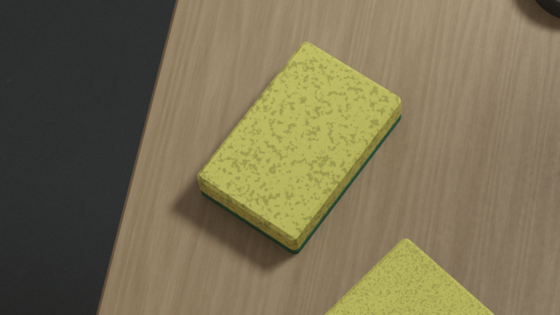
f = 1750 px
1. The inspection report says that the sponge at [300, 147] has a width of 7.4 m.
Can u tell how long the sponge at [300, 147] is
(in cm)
11.2 cm
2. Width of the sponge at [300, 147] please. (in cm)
That 7.4 m doesn't fit this picture. I'd estimate 7.4 cm.
